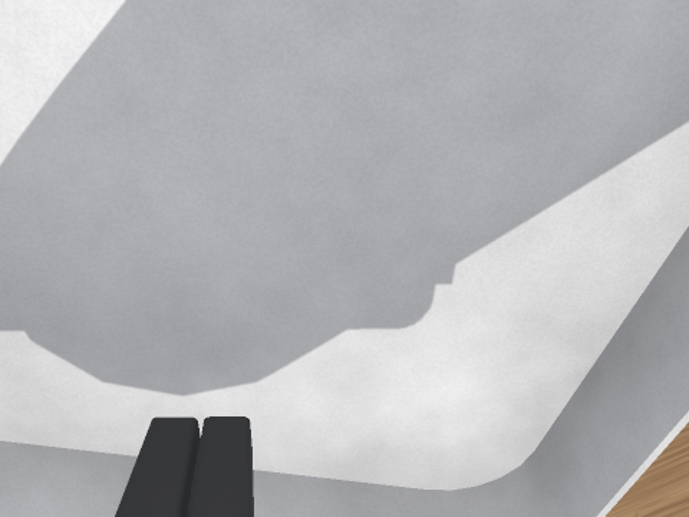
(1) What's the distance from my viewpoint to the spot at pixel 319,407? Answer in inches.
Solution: ~7.8 in
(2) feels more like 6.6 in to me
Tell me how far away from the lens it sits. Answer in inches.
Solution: ~7.8 in
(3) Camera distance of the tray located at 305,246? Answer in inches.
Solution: ~6.3 in
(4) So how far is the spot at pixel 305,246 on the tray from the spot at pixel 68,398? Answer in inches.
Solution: ~3.8 in
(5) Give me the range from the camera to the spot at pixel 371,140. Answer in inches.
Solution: ~5.6 in
